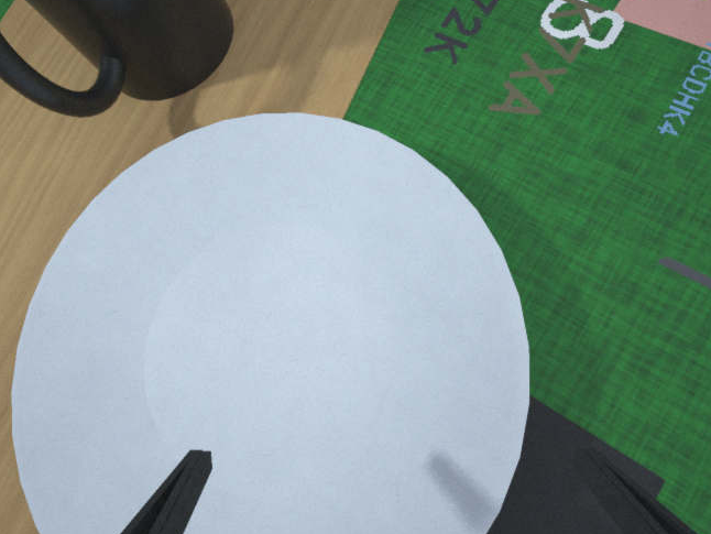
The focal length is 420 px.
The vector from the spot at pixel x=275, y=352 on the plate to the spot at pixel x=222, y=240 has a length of 5.2 centimeters.
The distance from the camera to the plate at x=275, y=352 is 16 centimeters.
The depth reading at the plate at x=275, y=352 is 16 centimeters.
